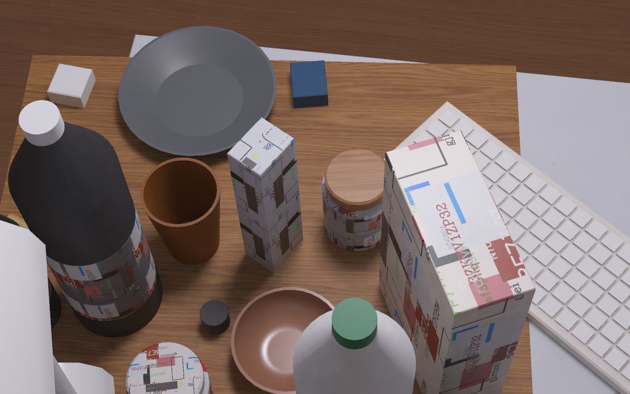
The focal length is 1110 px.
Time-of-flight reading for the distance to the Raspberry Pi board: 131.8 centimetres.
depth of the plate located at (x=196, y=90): 119.1 centimetres
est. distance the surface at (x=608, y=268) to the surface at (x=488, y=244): 28.3 centimetres
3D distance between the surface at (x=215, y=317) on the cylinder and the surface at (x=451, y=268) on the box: 30.5 centimetres
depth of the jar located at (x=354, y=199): 101.3 centimetres
